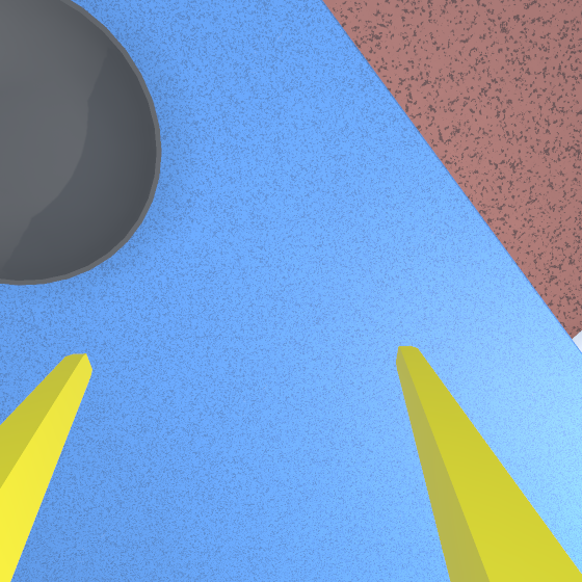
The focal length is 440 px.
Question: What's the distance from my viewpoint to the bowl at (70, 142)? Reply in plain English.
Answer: The bowl at (70, 142) sits 290 millimetres from the camera.

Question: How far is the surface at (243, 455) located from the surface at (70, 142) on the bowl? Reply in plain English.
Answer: The 3D distance between the surface at (70, 142) on the bowl and the surface at (243, 455) comes to 265 millimetres.

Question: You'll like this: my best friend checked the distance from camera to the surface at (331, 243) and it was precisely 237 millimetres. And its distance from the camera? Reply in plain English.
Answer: The distance between the lens and the surface at (331, 243) is 237 millimetres.

